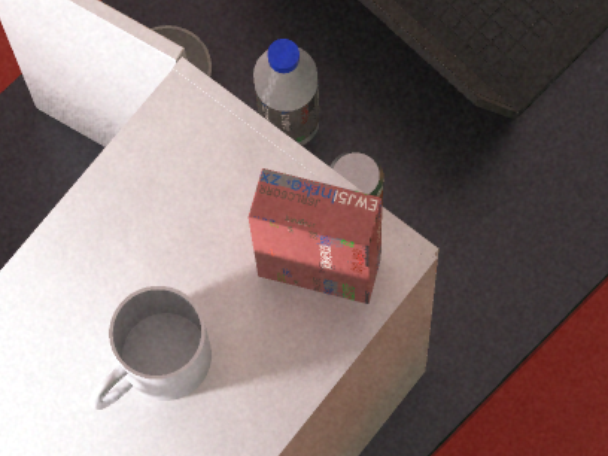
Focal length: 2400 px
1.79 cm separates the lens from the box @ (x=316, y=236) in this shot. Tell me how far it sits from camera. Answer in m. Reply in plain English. Roughly 1.79 m. The 1.79 cm figure must have the wrong number or unit.
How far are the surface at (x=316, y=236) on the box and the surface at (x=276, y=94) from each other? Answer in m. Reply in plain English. It's about 0.52 m.
